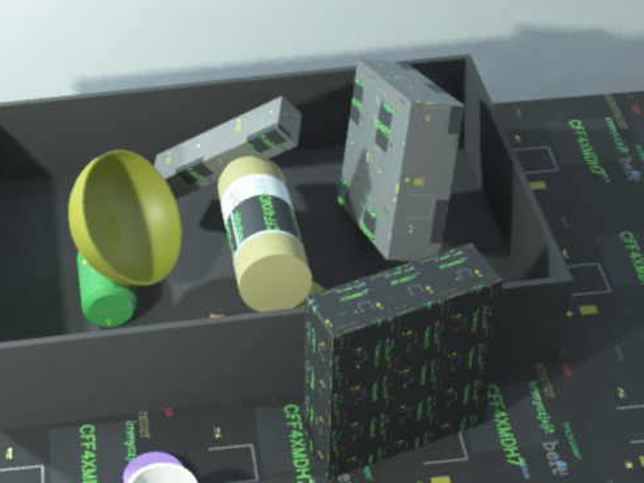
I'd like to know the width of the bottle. Around 0.08 m
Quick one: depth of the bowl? Around 1.7 m
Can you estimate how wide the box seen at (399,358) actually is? Around 0.2 m
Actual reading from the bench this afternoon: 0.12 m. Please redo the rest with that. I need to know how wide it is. 0.12 m
